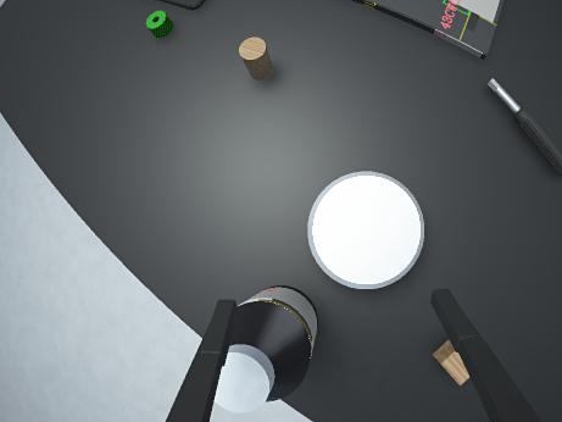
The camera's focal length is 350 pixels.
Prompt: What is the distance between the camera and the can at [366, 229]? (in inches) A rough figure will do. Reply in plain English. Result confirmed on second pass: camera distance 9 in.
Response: The answer is 9 in.

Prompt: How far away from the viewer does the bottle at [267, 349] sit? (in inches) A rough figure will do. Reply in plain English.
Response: 6 in from the camera.

